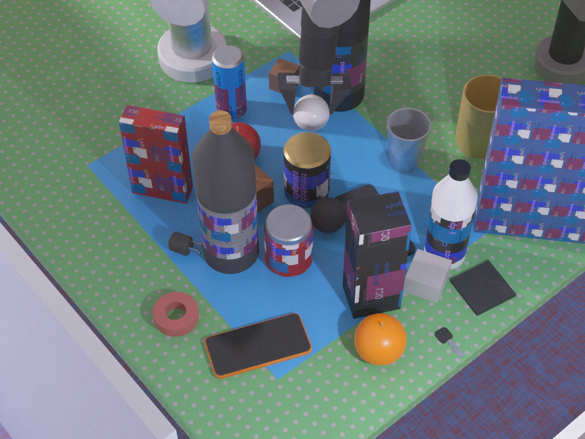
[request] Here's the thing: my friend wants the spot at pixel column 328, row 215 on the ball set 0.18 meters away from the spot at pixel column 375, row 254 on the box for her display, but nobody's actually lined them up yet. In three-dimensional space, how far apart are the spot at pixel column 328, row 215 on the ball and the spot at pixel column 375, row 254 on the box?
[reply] ~0.2 meters
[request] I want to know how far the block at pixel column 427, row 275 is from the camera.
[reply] ~1.71 meters
